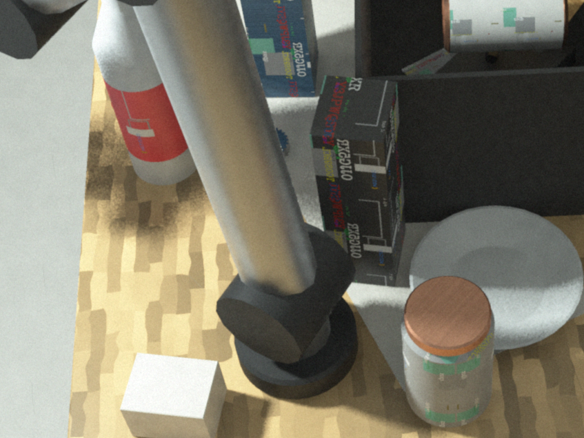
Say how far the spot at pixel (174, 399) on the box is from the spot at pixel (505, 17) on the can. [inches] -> 19.1 inches
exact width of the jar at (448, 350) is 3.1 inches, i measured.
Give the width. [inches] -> 3.1 inches
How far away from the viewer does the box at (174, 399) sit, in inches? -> 44.1 inches
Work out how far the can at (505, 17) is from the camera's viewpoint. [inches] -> 47.1 inches
